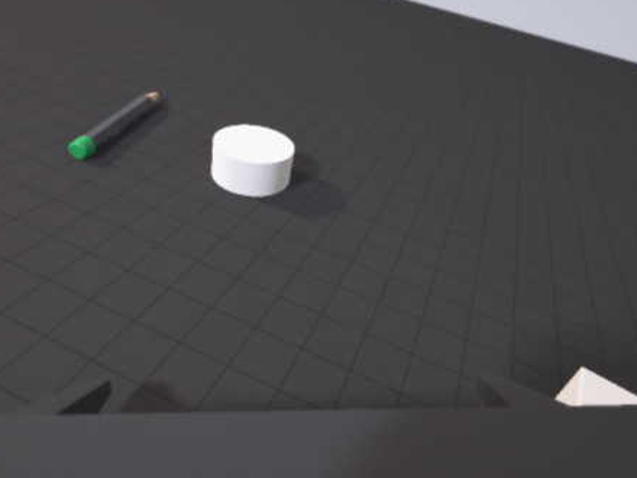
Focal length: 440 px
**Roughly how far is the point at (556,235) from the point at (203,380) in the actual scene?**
~227 millimetres

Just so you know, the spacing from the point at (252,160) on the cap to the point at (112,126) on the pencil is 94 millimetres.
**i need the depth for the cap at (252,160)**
~234 millimetres

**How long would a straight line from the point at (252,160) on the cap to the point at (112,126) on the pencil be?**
94 millimetres

